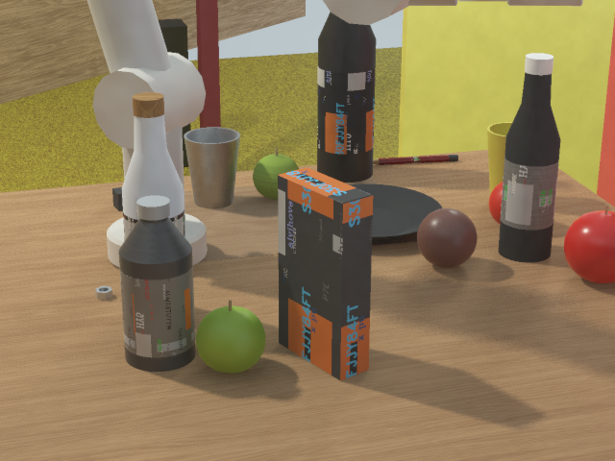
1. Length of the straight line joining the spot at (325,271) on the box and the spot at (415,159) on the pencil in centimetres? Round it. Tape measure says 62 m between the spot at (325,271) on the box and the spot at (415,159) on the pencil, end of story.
Roughly 62 centimeters. The 62 m figure must have the wrong number or unit.
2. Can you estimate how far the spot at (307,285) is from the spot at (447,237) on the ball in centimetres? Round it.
Roughly 25 centimeters in a straight line.
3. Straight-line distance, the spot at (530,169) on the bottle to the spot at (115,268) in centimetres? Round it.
It comes to 47 centimeters.
